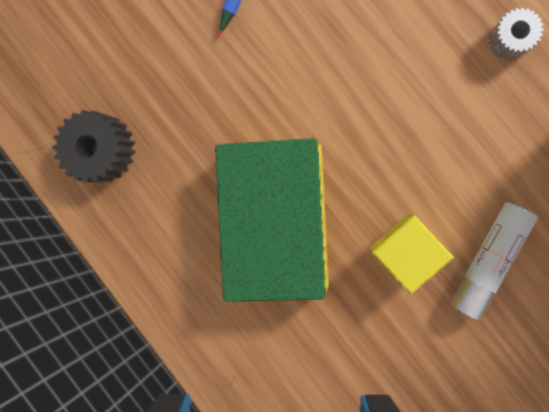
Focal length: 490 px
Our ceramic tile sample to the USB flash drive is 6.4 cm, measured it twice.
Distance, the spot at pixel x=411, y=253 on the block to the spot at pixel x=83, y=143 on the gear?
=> ~20.3 cm
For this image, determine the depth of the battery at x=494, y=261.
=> ~25.9 cm
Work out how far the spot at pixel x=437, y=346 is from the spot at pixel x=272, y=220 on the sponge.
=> ~12.2 cm
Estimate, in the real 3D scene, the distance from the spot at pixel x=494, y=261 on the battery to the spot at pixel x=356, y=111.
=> ~11.4 cm
